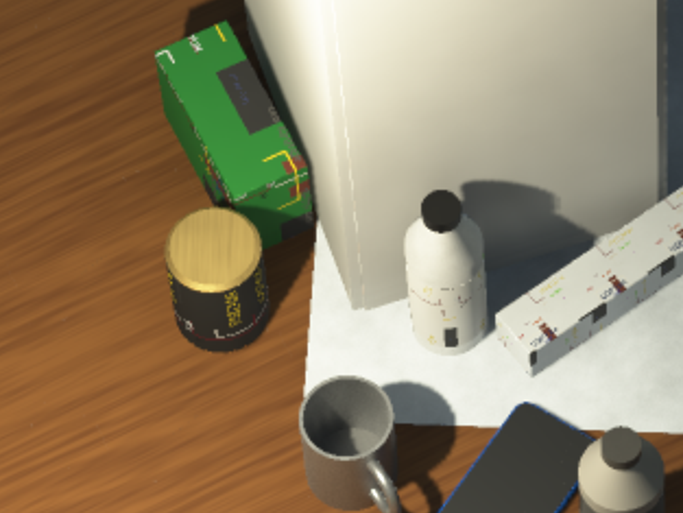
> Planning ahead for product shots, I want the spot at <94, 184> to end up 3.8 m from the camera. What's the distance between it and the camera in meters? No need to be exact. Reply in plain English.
That's 4.3 m.
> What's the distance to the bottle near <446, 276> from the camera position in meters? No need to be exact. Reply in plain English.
Roughly 4.1 m from the viewpoint.
